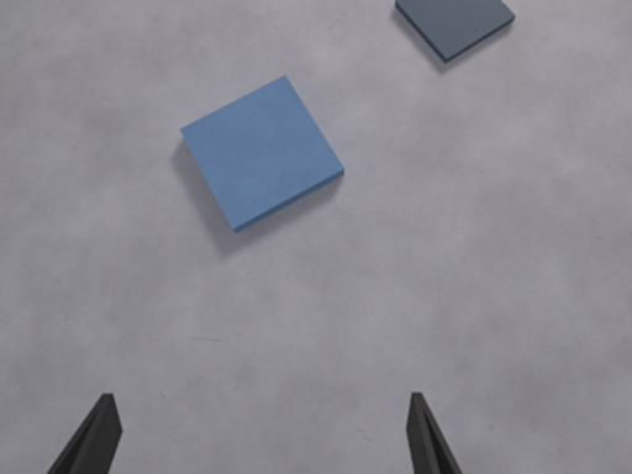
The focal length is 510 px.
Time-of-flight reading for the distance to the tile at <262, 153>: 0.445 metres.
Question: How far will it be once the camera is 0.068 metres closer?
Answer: 0.377 metres

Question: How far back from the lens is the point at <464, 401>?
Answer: About 0.391 metres

